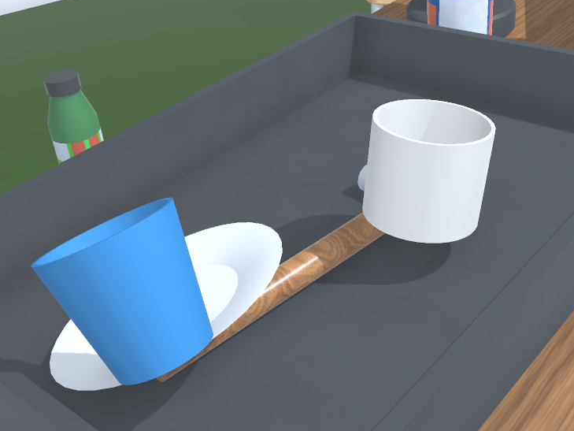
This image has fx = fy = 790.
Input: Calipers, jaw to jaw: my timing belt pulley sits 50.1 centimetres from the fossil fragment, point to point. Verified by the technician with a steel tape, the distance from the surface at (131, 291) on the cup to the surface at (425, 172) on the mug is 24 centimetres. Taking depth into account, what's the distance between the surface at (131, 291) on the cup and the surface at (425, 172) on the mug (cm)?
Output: 24 cm.
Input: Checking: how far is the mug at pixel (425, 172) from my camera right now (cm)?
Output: Roughly 57.4 cm.
